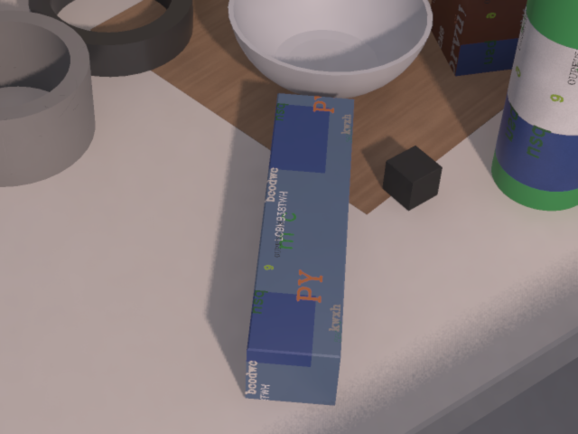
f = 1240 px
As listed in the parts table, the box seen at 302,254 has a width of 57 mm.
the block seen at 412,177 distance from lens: 899 mm
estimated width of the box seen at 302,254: 57 mm
